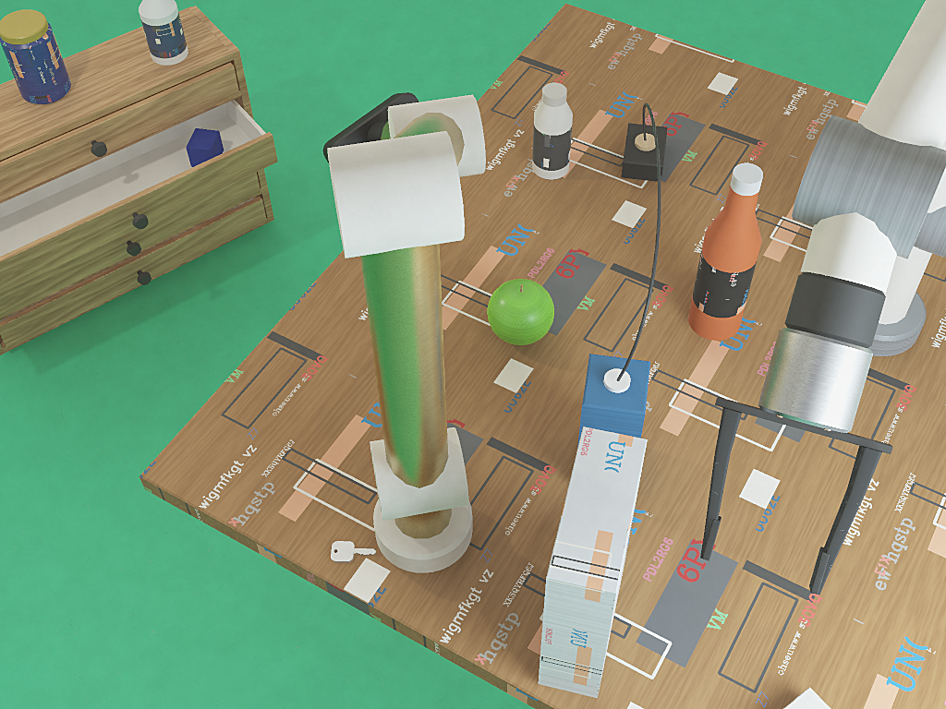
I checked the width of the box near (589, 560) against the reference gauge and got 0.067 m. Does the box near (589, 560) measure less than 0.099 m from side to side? yep
